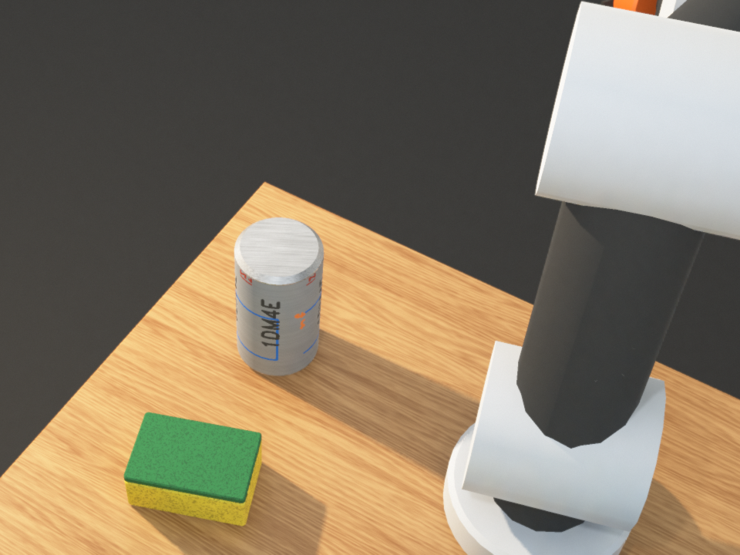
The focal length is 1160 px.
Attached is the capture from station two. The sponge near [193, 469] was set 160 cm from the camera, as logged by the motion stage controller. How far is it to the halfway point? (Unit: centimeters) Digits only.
80
